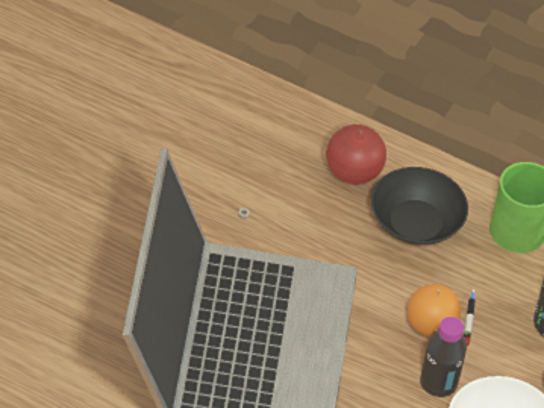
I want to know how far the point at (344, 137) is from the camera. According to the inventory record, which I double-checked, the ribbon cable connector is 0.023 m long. Around 4.39 m
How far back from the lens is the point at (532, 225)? Around 4.35 m
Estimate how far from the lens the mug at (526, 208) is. Around 4.32 m
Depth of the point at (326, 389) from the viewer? Around 4.2 m
